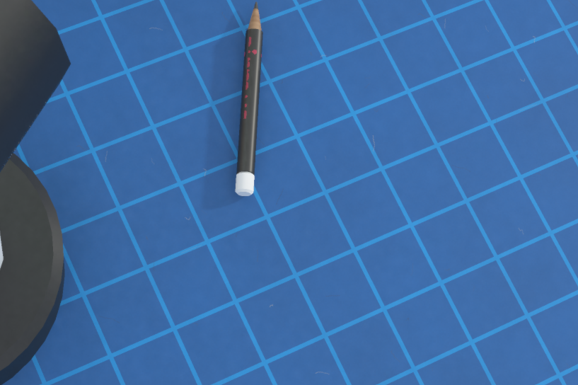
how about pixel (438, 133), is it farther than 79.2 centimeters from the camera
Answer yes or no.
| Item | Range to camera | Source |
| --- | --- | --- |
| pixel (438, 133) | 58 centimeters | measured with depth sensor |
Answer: no
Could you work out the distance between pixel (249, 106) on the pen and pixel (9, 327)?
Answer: approx. 14.9 centimeters
